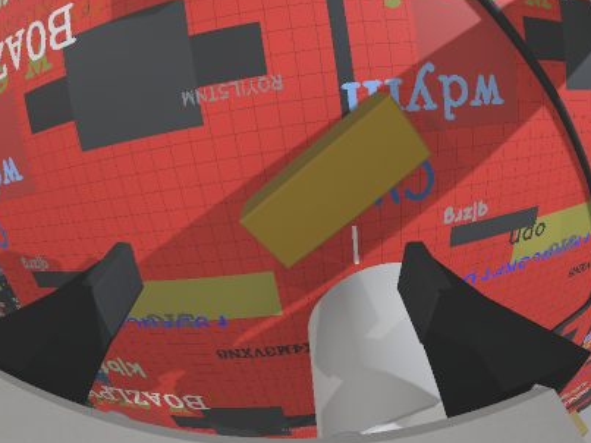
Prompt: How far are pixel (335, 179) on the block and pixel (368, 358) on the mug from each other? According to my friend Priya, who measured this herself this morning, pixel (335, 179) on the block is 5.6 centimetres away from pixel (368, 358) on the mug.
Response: 5.6 centimetres

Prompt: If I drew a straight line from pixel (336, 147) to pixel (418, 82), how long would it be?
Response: 4.2 centimetres

